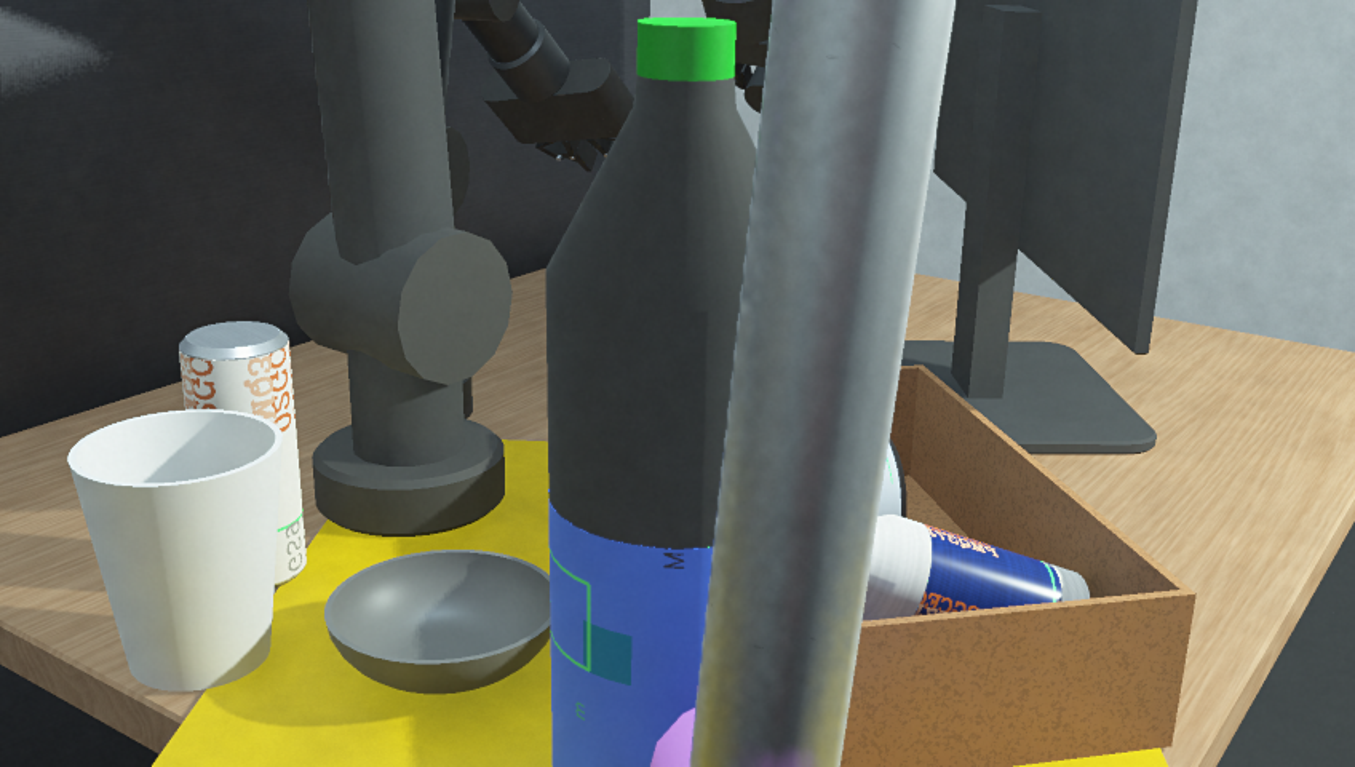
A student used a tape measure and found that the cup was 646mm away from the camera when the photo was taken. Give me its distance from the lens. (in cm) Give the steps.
Distance = 64.6 cm, as given
Answer: 64.6 cm
